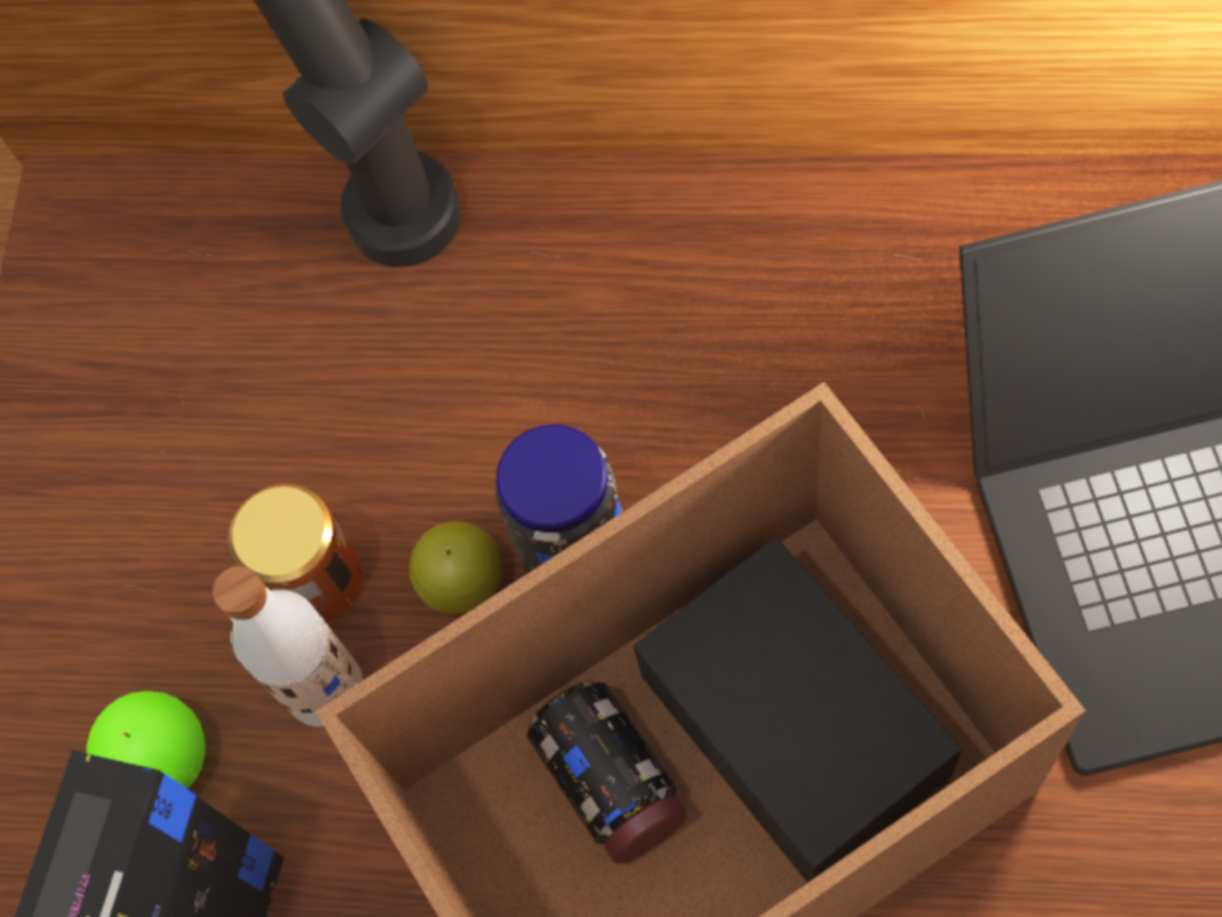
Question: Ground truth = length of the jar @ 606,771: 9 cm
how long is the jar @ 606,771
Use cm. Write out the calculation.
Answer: Actual size ≈ 9.0 cm (your figure)
Answer: 9.0 cm
